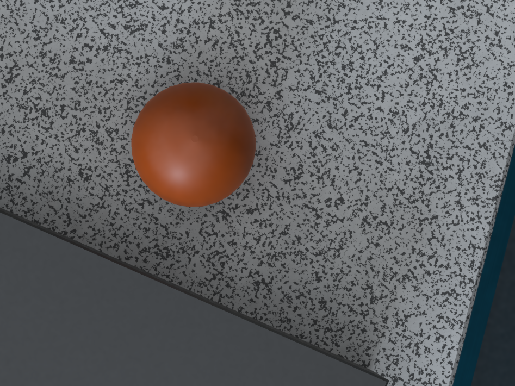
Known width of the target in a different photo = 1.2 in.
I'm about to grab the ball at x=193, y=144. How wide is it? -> The ball at x=193, y=144 has a width of 1.7 in.
